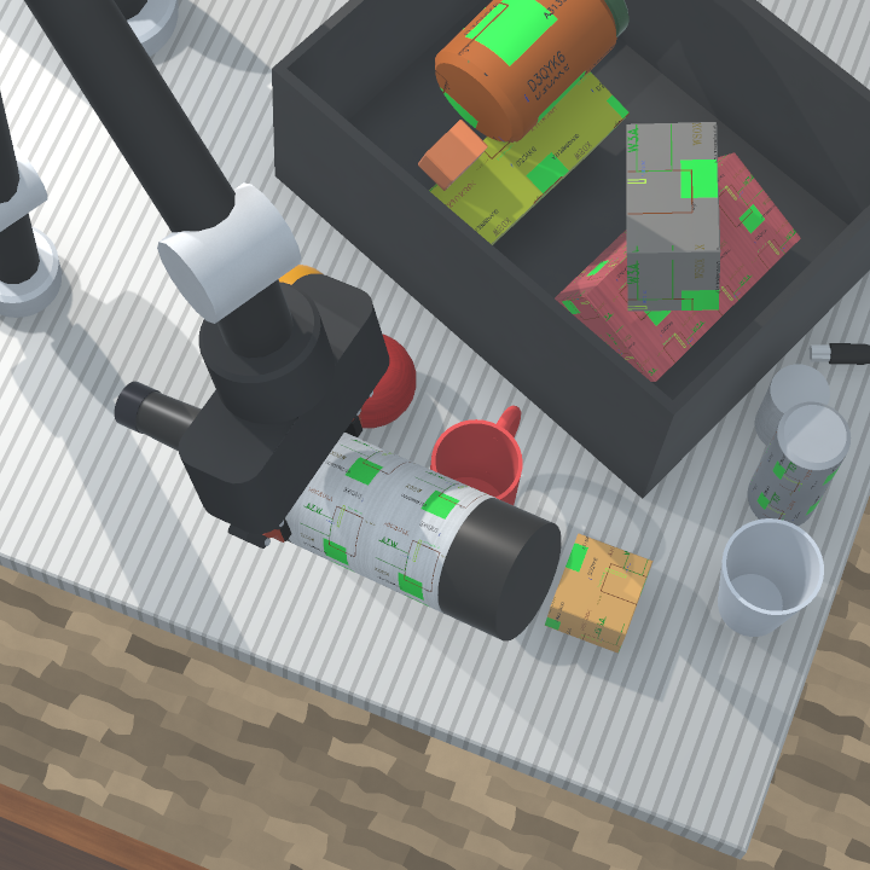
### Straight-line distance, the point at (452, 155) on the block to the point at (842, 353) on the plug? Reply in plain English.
About 36 cm.

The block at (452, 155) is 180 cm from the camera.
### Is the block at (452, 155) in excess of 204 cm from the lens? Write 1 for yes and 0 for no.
0

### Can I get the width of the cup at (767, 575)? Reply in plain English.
9 cm wide.

